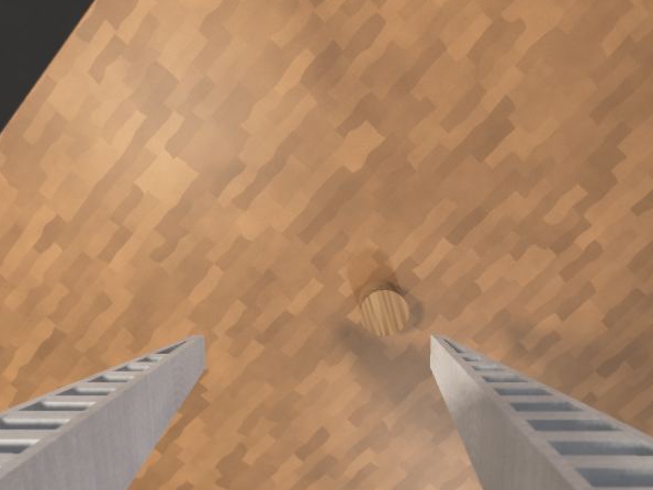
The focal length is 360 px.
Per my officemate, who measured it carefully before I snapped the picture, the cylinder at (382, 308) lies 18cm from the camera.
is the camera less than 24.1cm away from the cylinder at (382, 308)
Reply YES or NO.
YES
